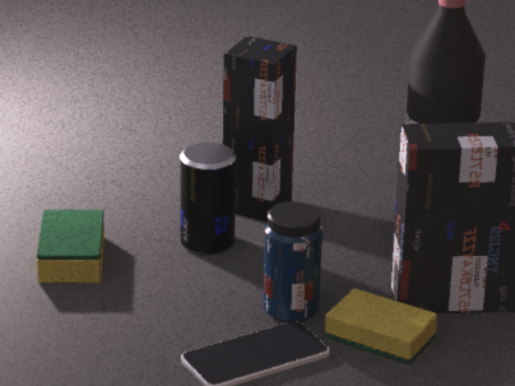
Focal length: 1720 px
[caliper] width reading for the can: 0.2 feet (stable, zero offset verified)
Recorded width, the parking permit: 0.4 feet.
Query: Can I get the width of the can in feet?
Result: 0.2 feet
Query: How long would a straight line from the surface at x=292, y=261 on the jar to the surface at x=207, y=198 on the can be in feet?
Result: 0.6 feet
